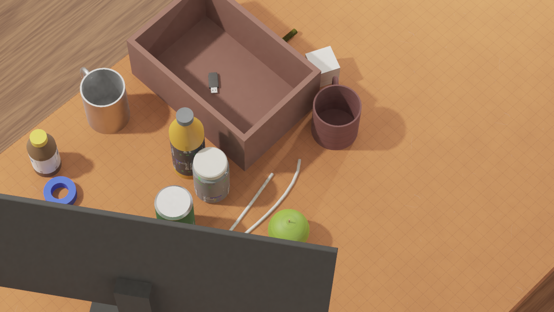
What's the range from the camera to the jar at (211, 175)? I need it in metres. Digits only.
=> 2.19
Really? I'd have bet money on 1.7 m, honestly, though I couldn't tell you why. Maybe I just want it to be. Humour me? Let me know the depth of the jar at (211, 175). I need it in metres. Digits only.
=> 2.19
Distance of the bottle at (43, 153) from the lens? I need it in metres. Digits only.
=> 2.23
